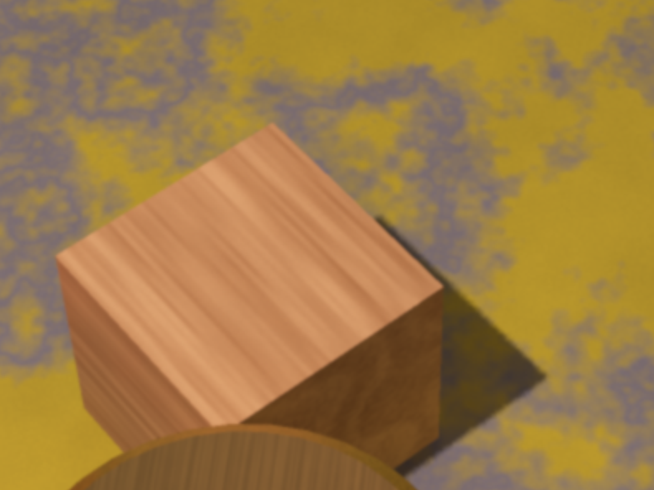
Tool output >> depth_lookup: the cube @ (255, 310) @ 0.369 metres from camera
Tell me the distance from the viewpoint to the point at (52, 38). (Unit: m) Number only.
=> 0.465
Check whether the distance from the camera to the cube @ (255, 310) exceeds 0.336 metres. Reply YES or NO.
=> YES
